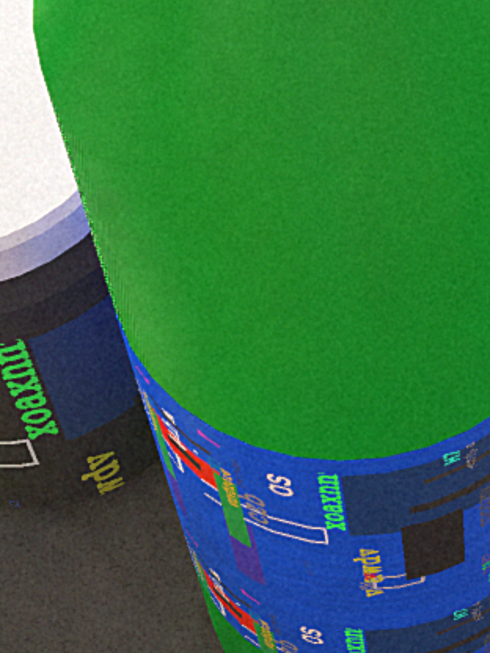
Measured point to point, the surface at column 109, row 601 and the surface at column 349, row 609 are 0.111 metres apart.
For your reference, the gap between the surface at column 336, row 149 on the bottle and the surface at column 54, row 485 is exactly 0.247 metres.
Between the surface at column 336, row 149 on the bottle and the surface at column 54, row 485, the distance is 0.247 metres.
